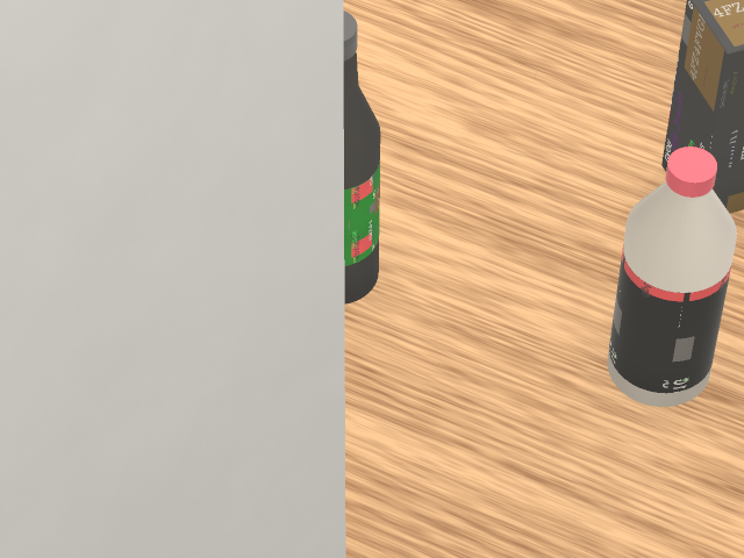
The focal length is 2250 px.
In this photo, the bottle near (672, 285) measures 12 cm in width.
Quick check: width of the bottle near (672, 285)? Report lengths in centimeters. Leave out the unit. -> 12
